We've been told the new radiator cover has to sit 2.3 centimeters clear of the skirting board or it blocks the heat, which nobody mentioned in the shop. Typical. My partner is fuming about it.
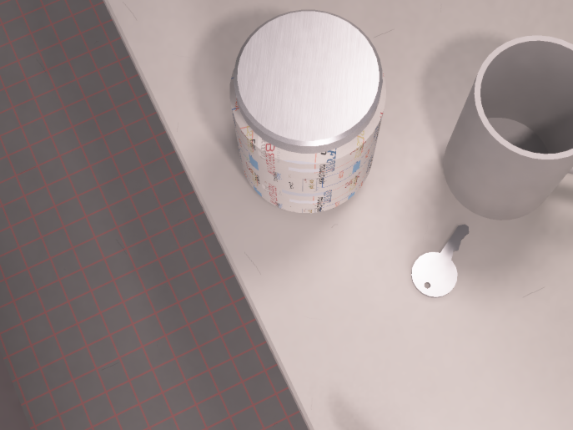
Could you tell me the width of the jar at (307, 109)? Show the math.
Distance from the camera ~ 50.2 cm
Opposite edges: (232, 111), (383, 111)
Size in pixels = 383 - 232 = 151 px
Focal length ~ 960 px
Physical size = distance from the camera * size in pixels / focal length = 50.2 * 151 / 960 = 7.9 cm
